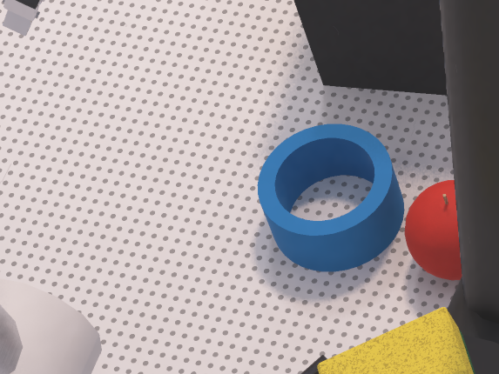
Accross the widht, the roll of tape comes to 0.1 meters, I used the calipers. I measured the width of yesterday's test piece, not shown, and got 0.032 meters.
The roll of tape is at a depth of 2.2 meters.
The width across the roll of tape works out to 0.1 meters.
